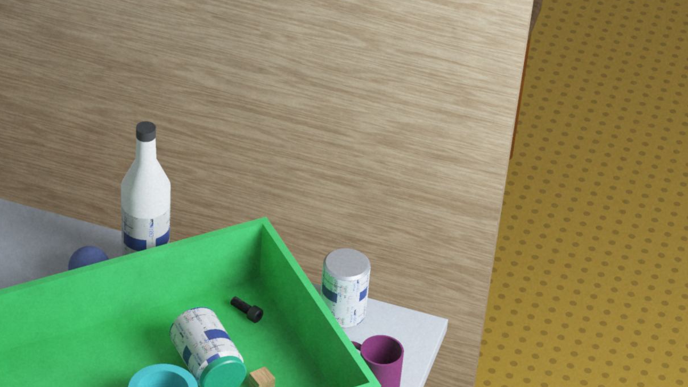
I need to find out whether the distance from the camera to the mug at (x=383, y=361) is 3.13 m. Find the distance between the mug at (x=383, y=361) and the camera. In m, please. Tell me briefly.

Relative to the camera, the mug at (x=383, y=361) sits at a depth of 3.14 m.

